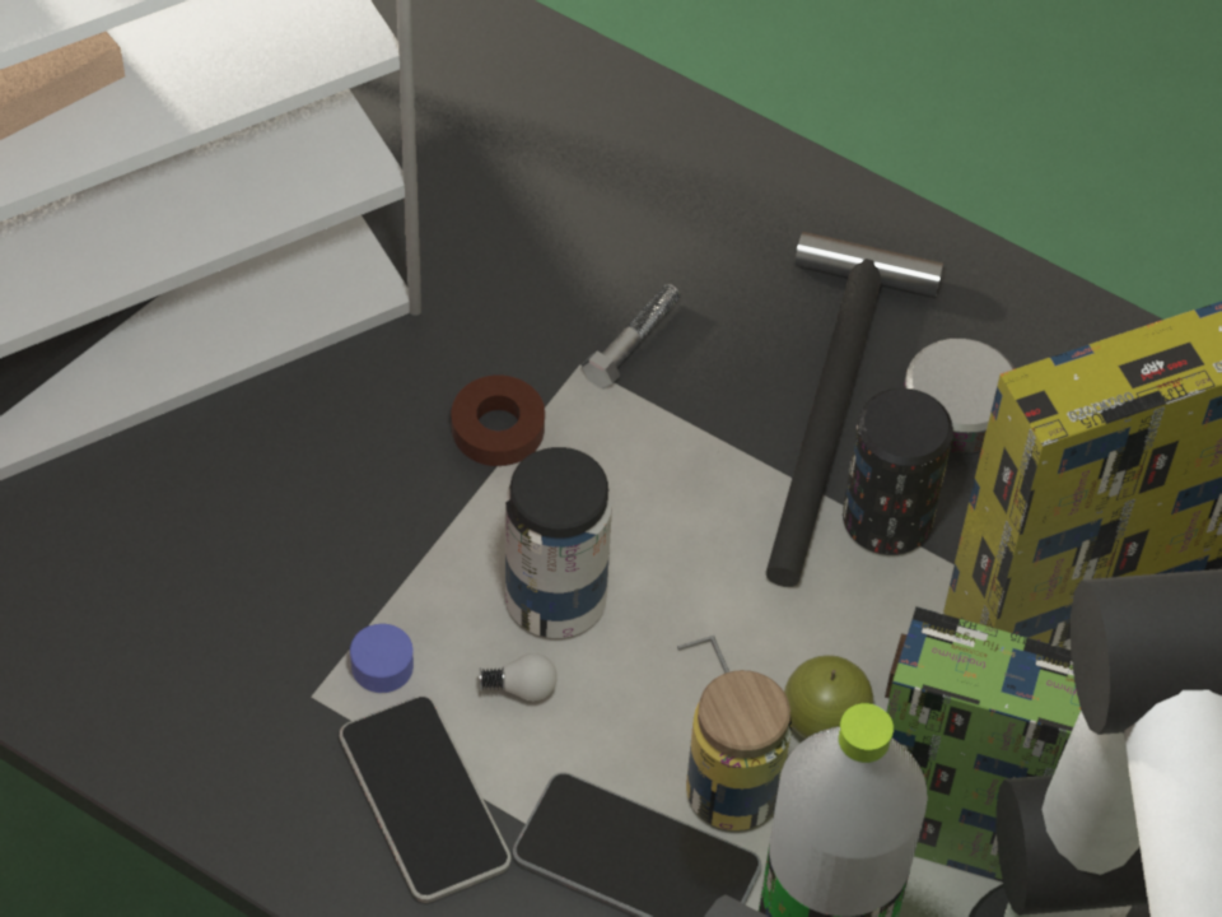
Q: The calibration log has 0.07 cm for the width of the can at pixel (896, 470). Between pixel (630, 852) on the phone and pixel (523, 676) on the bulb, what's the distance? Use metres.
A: ~0.14 meters
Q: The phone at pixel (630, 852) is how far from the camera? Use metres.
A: ~1.97 meters
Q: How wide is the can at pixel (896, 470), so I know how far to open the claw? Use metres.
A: It looks closer to 0.07 meters, so I'd double-check that 0.07 cm.
